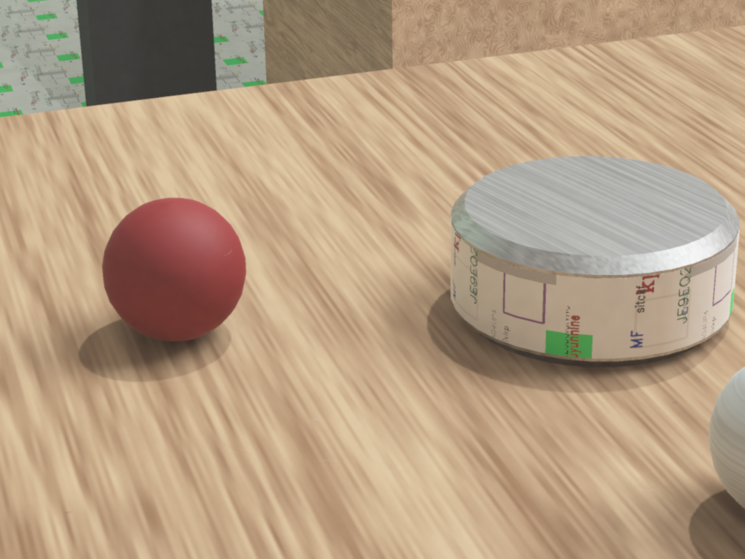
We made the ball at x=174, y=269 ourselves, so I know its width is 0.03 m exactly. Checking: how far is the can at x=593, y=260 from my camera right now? It's 0.33 m away.
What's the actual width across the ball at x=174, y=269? 0.03 m
